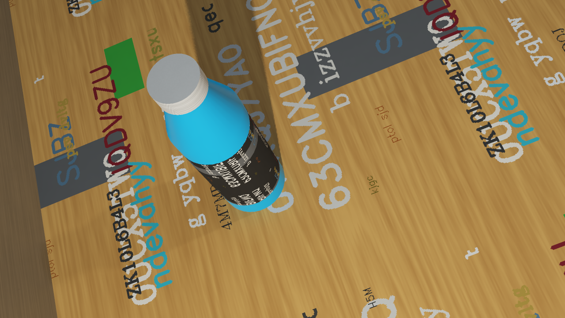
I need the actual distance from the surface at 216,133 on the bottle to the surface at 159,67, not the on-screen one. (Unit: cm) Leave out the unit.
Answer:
4.8
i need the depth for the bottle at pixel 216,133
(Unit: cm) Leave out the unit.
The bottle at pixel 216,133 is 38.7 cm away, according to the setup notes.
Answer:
38.7
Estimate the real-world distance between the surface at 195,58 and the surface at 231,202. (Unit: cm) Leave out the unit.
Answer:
14.9
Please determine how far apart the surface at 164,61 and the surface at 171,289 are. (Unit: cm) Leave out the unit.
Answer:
19.8
